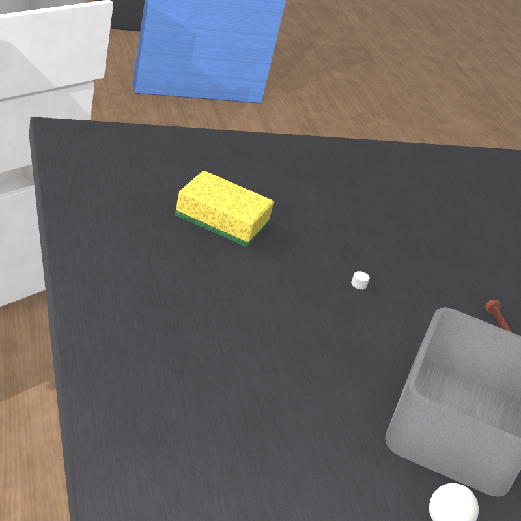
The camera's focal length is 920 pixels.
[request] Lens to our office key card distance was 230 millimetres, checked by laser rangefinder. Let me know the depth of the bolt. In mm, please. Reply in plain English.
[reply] 1006 millimetres from the camera.
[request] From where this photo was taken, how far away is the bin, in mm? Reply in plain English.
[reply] That's 906 millimetres.
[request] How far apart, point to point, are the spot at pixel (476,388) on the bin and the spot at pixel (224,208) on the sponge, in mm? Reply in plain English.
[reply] About 327 millimetres.
